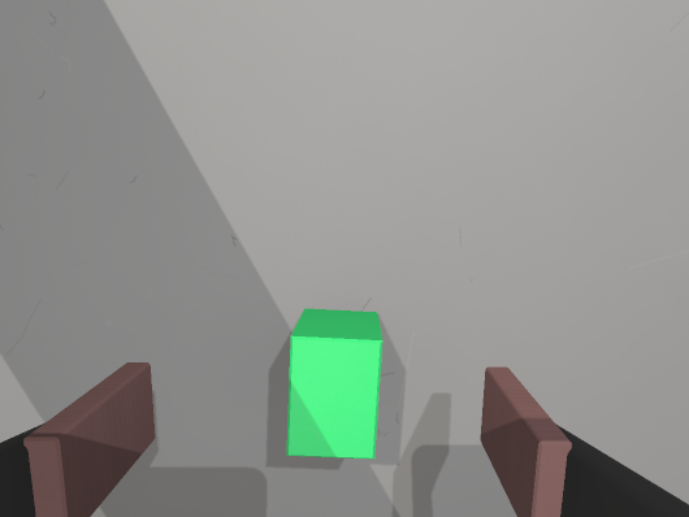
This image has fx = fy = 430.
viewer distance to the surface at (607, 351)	14.6 centimeters
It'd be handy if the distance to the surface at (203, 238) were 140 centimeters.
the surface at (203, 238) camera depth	14.5 centimeters
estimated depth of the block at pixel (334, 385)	11.7 centimeters
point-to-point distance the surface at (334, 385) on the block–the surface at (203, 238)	6.6 centimeters
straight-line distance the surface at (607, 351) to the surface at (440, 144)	9.3 centimeters
